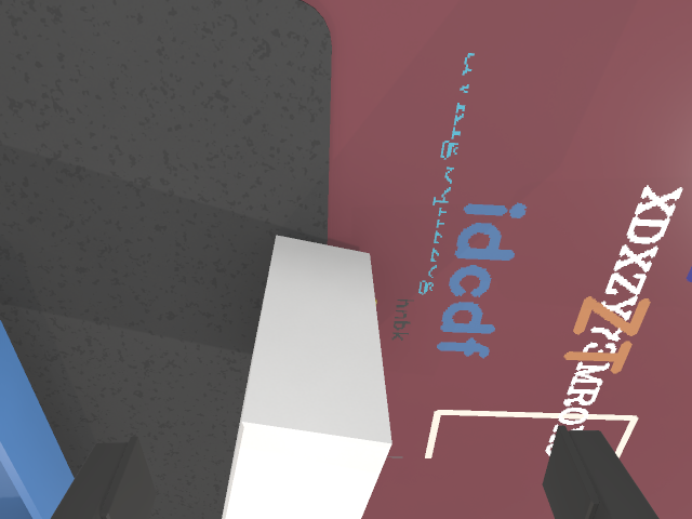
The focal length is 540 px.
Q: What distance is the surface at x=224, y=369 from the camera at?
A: 23.9 centimetres.
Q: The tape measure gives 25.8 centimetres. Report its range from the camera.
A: 25.8 centimetres.
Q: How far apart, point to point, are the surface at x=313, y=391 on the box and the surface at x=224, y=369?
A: 11.9 centimetres.
